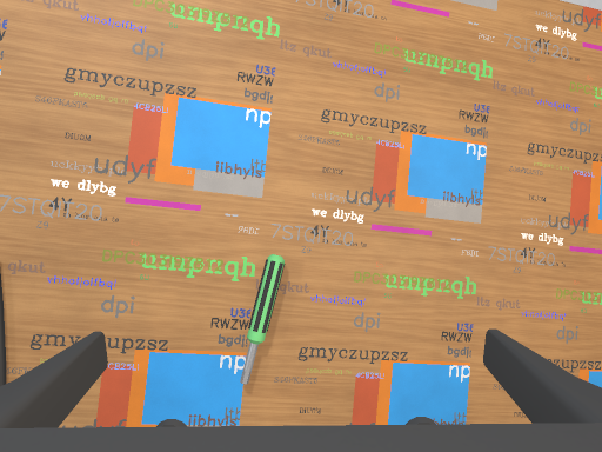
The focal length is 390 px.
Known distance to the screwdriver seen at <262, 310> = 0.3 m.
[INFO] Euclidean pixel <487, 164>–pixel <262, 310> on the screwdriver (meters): 0.241
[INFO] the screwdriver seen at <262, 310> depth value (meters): 0.3
